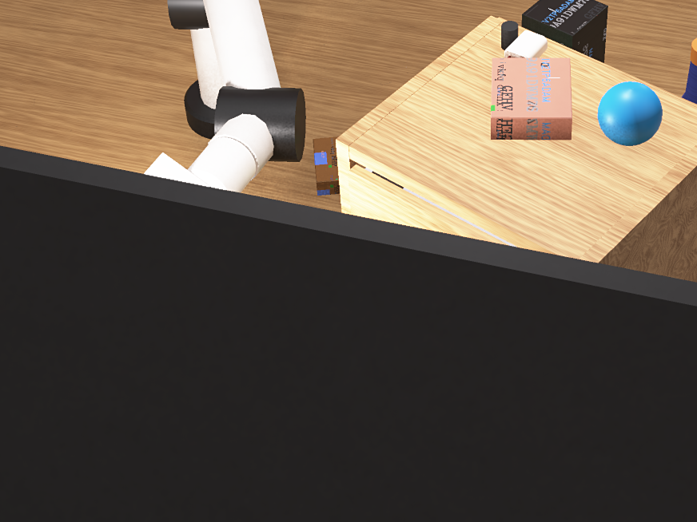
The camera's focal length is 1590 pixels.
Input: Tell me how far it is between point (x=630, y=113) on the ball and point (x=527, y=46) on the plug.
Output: 0.16 m
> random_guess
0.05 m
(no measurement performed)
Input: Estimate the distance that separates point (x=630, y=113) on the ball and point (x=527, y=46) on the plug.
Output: 0.16 m
